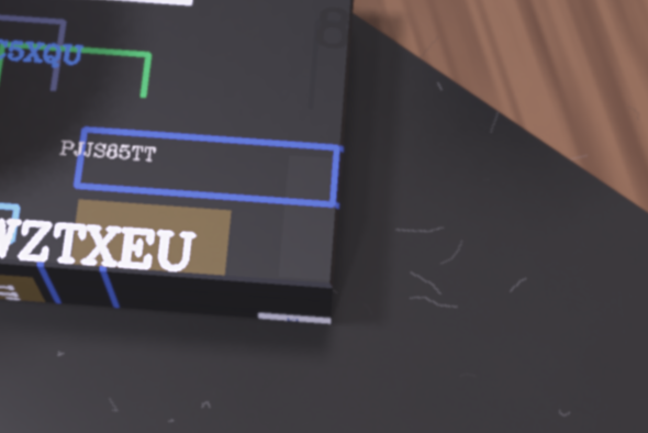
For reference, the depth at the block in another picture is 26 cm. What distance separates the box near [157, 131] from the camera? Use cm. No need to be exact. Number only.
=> 32
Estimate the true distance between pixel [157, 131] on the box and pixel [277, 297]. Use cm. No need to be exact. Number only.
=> 4
